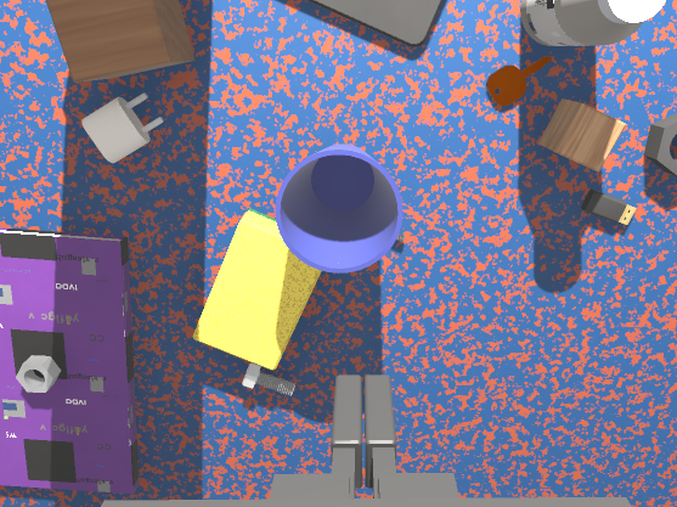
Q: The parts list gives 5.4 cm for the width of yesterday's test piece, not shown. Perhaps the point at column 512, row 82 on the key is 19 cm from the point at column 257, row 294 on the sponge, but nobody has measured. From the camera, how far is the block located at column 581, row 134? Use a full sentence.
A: The range from the camera to the block located at column 581, row 134 is 38.3 cm.
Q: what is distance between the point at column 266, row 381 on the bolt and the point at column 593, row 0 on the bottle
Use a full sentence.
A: A string stretched from the point at column 266, row 381 on the bolt to the point at column 593, row 0 on the bottle would measure 35.4 cm.
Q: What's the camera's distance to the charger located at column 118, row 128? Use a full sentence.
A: Seen from the camera, the charger located at column 118, row 128 lies at a depth of 41.9 cm.
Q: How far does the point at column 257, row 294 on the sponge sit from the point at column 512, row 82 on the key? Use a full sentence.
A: The direct distance between the point at column 512, row 82 on the key and the point at column 257, row 294 on the sponge works out to 23.8 cm.
